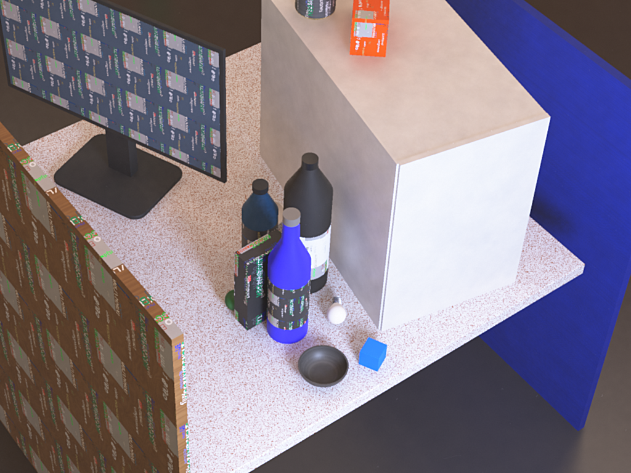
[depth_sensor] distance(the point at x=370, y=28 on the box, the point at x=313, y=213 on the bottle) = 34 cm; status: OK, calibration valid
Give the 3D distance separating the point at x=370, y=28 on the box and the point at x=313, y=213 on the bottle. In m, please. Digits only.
0.34
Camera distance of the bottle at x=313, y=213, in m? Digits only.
2.47
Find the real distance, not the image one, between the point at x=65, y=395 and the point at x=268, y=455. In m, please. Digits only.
0.45
